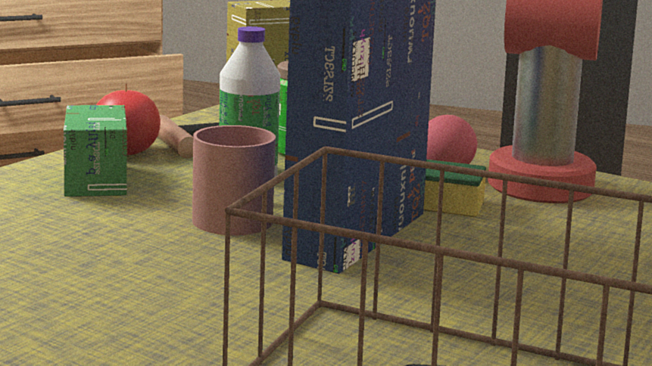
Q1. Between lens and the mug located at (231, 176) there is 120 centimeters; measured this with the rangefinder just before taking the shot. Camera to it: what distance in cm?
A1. 120 centimeters.

